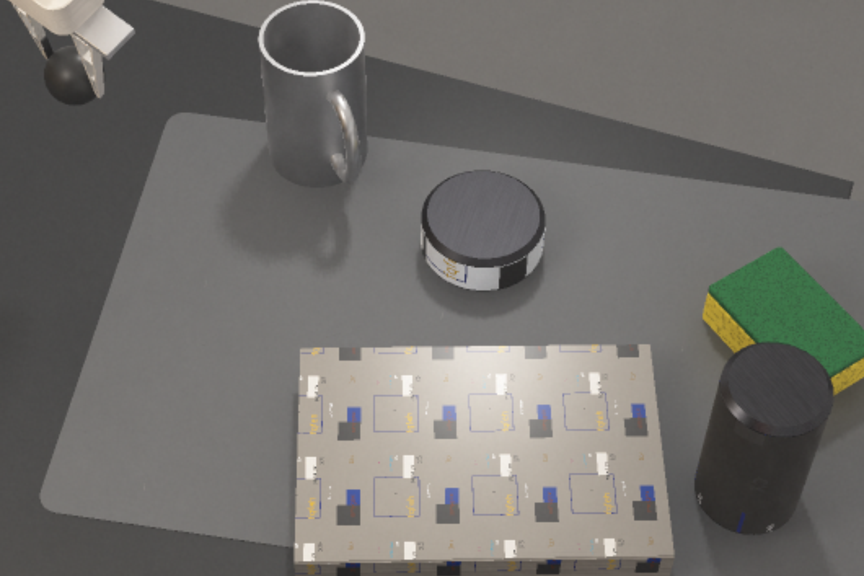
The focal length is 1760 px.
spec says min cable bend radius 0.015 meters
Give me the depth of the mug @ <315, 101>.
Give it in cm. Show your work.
Physical size ~ 6.8 cm
Edges: (264, 95), (365, 92)
Size in pixels = sqrt((365 - 264)**2 + (95 - 92)**2) = 101 px
Depth = focal length * physical size / size in pixels = 1760 * 6.8 / 101 = 118.5 cm
